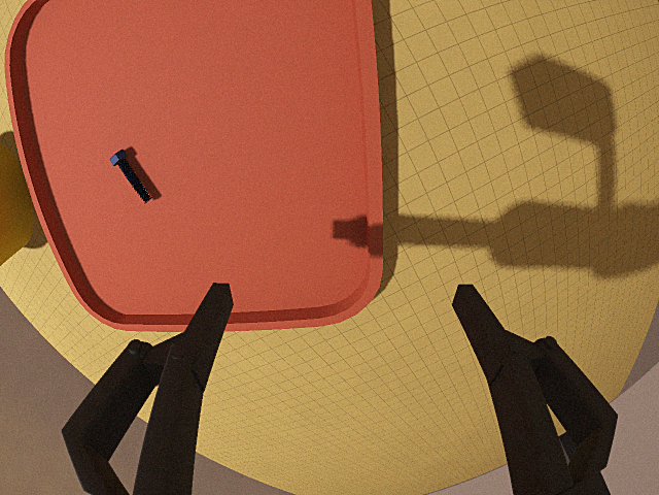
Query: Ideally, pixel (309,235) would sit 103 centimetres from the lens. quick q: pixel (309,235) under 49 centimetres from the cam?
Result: Yes
